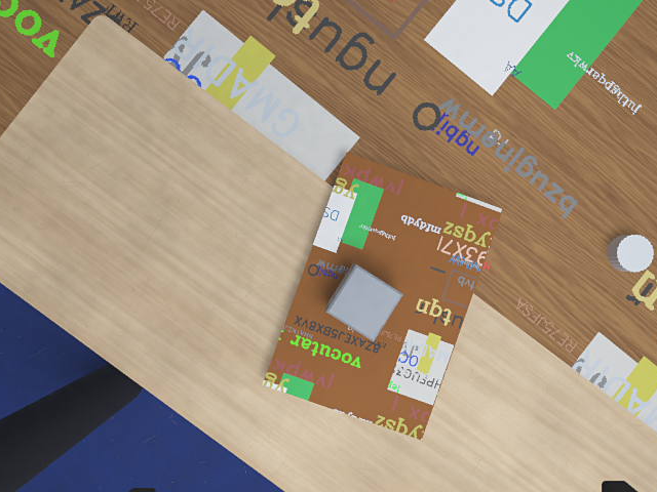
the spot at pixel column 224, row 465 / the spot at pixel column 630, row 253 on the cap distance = 92.8 cm
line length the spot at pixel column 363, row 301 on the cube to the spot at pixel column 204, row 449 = 86.4 cm
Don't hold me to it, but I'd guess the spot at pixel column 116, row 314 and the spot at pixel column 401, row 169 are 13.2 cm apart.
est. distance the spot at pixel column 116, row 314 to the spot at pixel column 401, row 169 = 24.3 cm
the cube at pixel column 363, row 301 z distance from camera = 34.4 cm
